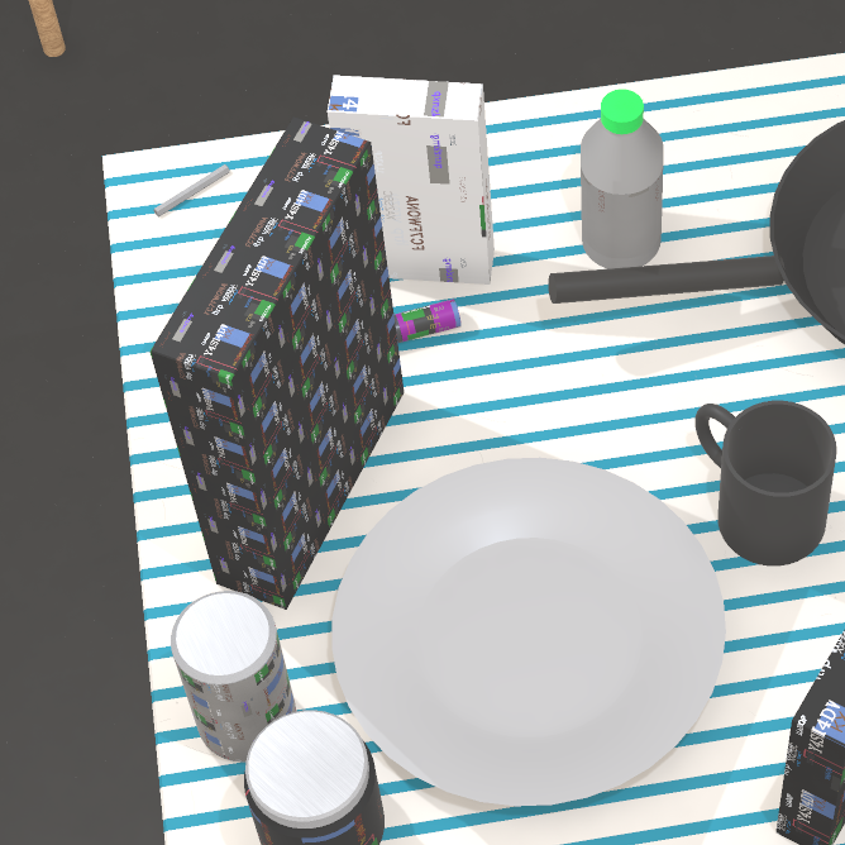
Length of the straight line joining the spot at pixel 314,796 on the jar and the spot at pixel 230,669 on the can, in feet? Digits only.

0.3

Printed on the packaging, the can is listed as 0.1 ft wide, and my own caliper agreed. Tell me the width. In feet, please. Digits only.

0.1

